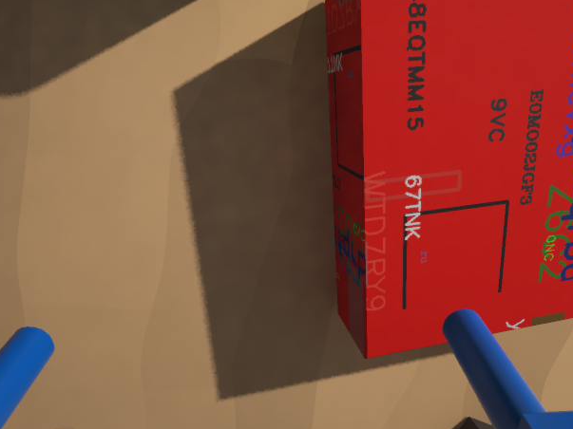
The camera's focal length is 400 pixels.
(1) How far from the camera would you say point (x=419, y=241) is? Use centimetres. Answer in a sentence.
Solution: Its depth is about 15 centimetres.
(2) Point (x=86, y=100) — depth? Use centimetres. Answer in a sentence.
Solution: Point (x=86, y=100) sits about 15 centimetres away.
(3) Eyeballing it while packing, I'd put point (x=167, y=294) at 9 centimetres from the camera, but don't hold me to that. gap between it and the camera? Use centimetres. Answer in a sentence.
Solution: Point (x=167, y=294) sits about 18 centimetres away.
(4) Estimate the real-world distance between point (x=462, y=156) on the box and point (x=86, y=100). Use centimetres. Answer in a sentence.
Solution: I get 14 centimetres.
